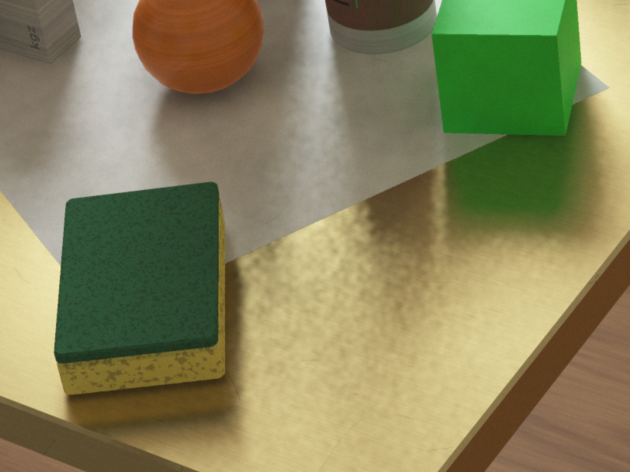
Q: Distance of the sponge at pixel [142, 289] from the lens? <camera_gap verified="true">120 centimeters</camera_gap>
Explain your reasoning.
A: Distance ~ 120.0 cm (as stated)
No estimate is needed, so the answer is 120.0 cm.
